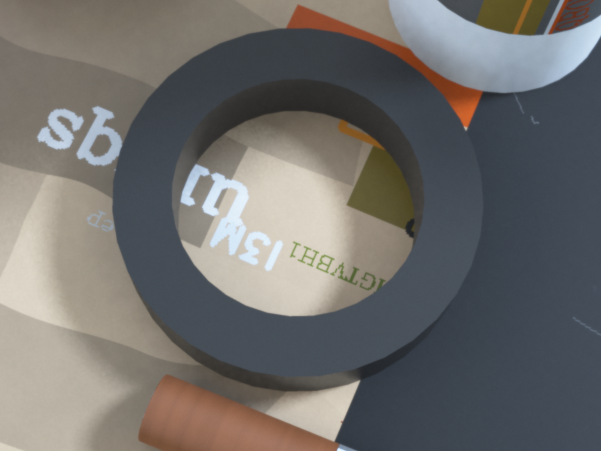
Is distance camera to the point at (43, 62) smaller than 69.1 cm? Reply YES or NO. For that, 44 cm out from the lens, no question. YES.
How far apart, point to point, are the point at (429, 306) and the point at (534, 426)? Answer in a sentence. I get 6.2 cm.
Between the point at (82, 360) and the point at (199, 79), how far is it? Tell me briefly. Straight line: 11.1 cm.
